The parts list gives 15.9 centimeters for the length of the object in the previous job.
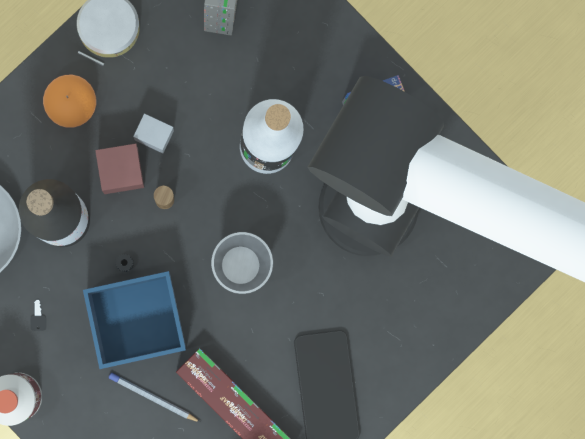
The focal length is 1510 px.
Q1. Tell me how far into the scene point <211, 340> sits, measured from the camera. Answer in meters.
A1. 2.07 m.

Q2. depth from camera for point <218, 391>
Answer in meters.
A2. 2.03 m.

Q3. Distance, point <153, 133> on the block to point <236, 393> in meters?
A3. 0.37 m.

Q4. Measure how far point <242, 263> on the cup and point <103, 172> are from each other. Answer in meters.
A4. 0.23 m.

